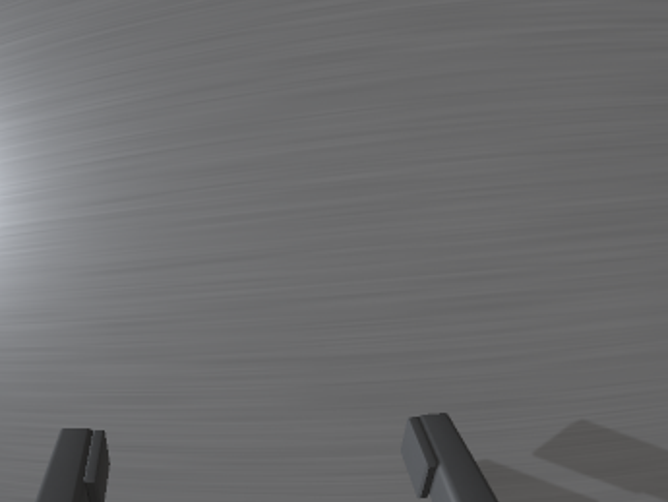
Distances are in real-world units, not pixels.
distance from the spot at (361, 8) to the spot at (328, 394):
9 cm
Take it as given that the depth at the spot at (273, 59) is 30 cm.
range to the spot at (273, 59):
30 cm
